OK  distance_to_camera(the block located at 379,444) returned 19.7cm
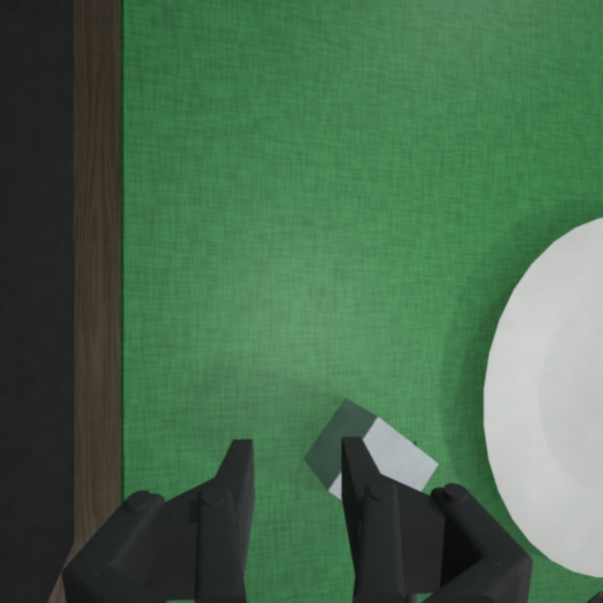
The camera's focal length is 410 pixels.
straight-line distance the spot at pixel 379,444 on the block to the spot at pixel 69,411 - 77.9cm.
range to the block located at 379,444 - 19.7cm.
